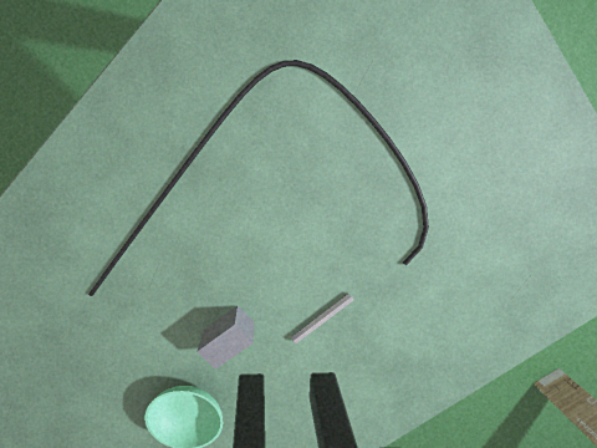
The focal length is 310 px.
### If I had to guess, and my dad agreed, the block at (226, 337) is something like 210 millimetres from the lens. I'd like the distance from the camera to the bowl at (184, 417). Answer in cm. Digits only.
38.2

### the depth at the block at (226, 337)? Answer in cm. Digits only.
31.5

